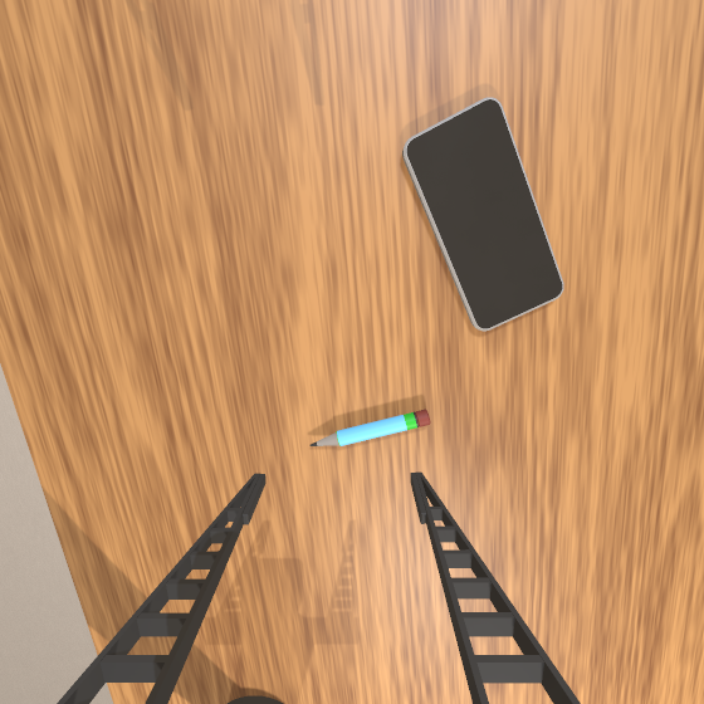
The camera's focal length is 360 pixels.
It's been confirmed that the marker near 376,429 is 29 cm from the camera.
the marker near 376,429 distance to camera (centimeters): 29
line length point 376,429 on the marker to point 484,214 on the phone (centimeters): 17.8
